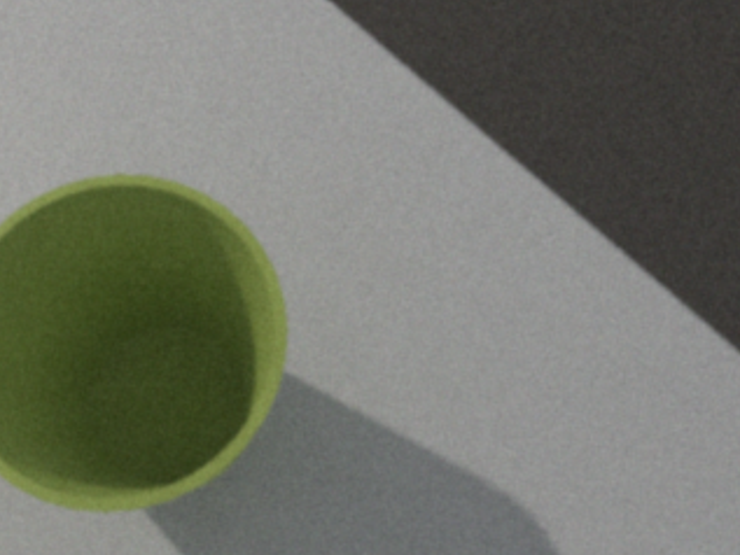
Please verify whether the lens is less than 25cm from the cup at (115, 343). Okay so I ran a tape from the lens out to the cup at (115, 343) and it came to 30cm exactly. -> No
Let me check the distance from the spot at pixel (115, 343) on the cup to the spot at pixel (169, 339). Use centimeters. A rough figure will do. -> 2cm
